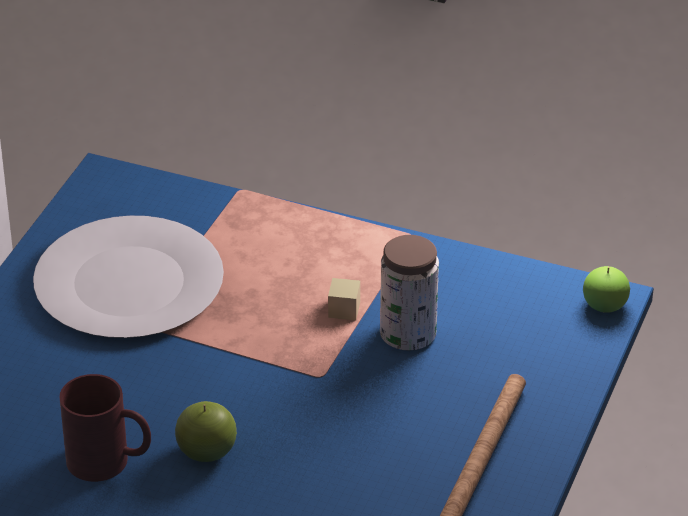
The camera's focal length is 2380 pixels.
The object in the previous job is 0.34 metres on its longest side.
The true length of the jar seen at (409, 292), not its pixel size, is 0.16 metres.
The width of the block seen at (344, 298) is 0.04 metres.
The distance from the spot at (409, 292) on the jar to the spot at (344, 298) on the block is 0.13 metres.
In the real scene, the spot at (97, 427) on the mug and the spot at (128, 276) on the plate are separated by 0.4 metres, point to point.
